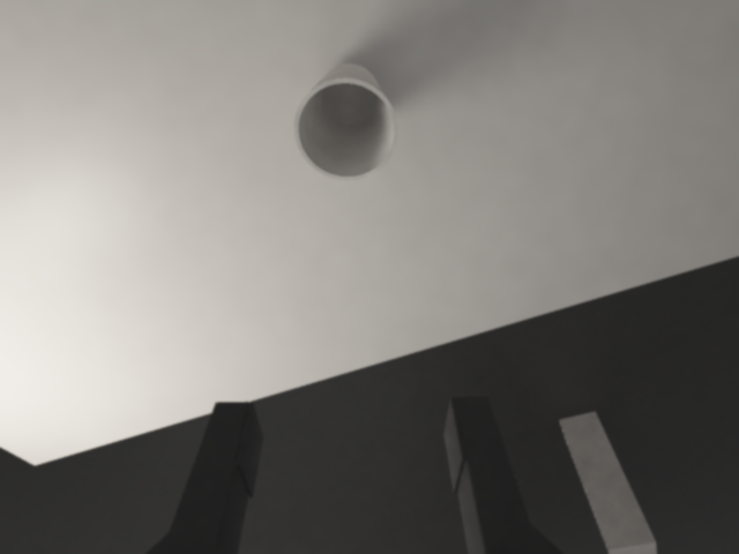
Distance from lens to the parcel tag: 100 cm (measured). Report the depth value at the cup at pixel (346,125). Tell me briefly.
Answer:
It's about 38 cm away.
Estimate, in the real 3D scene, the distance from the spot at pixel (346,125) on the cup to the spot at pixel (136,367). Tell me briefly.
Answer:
Looks like 43.3 cm.
